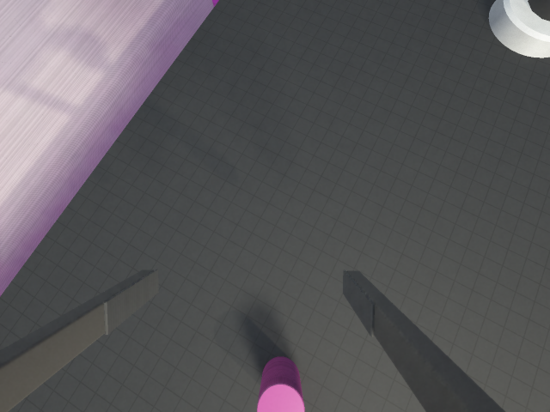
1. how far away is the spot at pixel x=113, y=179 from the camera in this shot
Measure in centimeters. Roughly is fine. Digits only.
22
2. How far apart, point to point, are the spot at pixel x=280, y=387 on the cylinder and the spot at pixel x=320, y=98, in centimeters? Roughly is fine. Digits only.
25
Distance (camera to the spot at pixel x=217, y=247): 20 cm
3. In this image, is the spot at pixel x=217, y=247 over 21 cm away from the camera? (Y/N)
N
